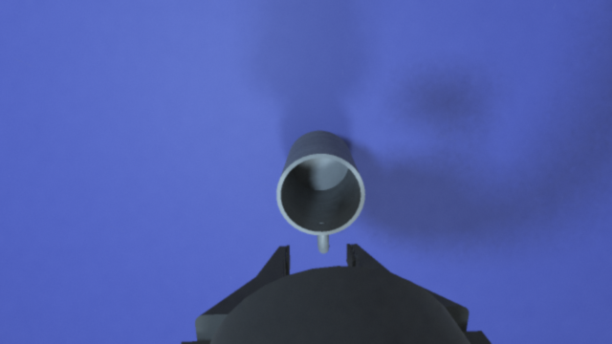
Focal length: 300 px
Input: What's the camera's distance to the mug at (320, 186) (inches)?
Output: The depth is 12.3 in.
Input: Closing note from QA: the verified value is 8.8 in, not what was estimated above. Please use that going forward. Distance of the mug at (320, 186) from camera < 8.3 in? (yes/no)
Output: no
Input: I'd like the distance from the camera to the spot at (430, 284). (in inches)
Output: It's 9.9 in away.
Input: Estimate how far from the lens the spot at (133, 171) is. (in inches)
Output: 9 in.
